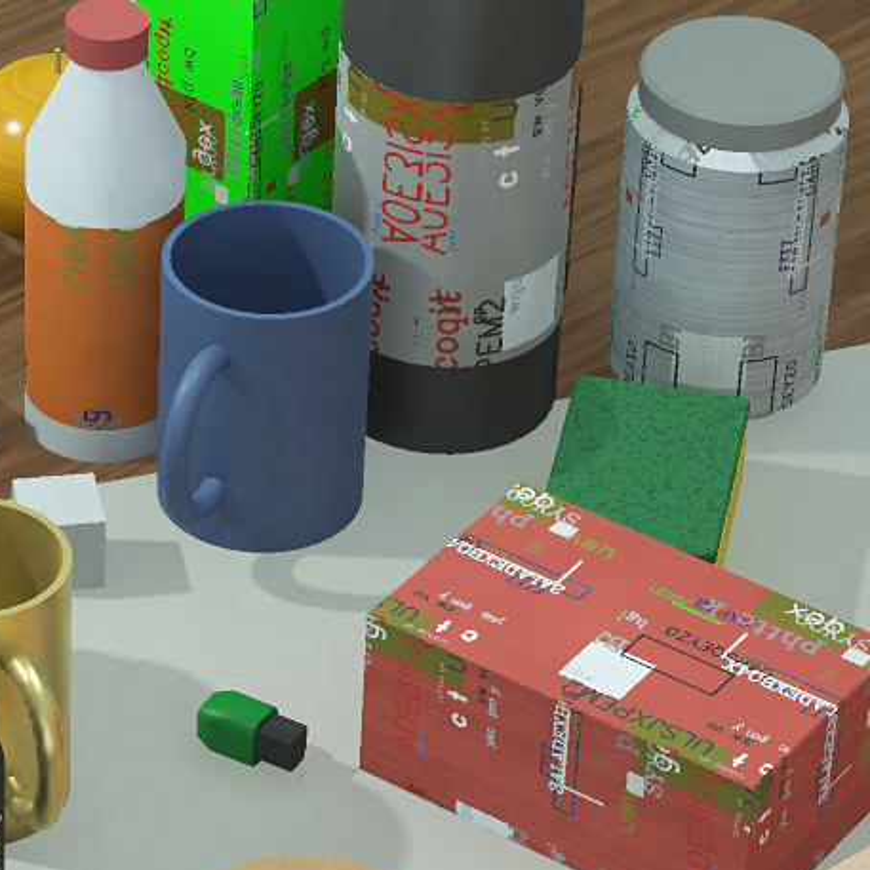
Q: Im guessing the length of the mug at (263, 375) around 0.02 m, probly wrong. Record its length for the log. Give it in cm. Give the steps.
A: Distance from the camera ≈ 189.7 cm
Opposite edges: (255, 550), (270, 200)
Apparent size = √((270 - 255)² + (550 - 200)²) = 350 px
Focal length ≈ 5210 px
True size = distance from the camera · apparent size / focal length = 189.7 · 350 / 5210 = 12.7 cm
